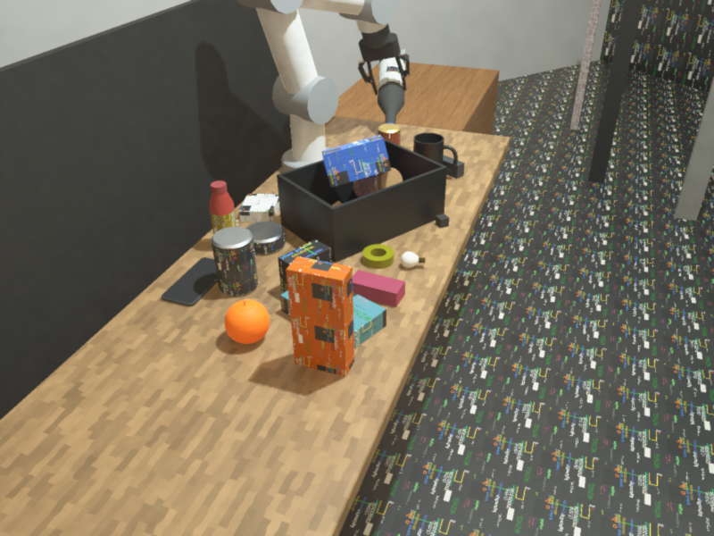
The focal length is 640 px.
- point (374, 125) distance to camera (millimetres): 1897
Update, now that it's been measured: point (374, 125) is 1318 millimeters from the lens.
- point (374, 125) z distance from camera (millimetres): 1318
